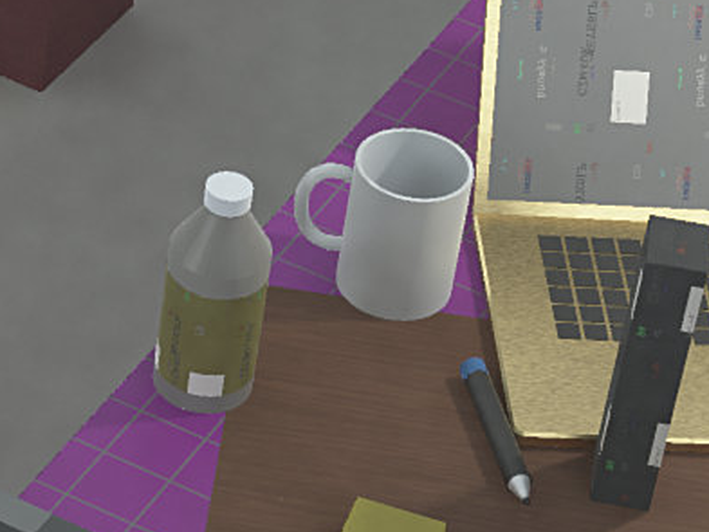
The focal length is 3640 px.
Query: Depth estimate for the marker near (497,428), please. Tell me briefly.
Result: Around 2.39 m.
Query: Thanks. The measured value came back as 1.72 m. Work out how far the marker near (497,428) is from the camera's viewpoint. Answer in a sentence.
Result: I'll go with the given 1.72 m.
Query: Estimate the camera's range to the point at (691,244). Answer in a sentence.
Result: That's 1.63 m.
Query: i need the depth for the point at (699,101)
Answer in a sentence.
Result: That's 1.86 m.
